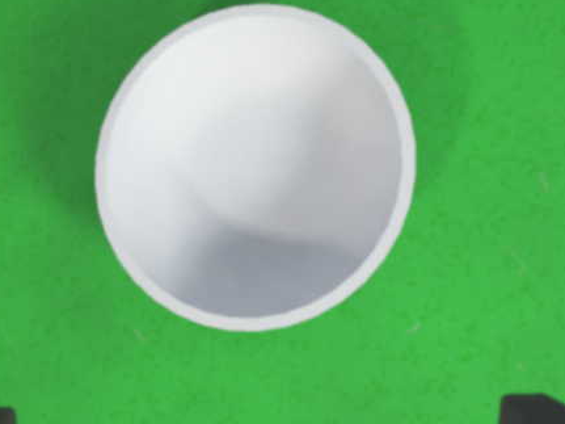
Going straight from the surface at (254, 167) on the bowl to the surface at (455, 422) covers 3.3 in.
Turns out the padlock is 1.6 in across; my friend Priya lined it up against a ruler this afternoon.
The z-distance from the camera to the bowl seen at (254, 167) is 8 in.
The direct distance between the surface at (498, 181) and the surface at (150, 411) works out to 4.4 in.
